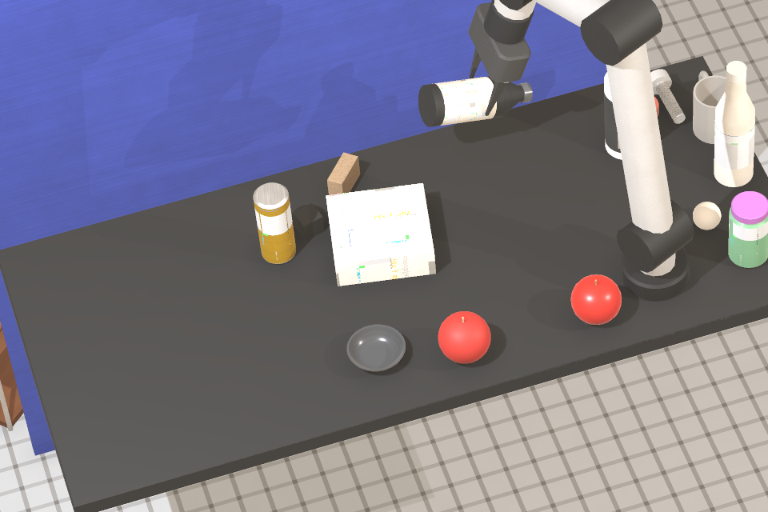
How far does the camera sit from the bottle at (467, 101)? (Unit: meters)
approximately 4.67 m
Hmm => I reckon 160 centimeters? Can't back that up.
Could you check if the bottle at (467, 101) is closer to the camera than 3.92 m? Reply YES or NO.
NO
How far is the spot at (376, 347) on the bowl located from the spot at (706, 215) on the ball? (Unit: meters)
approximately 0.54 m
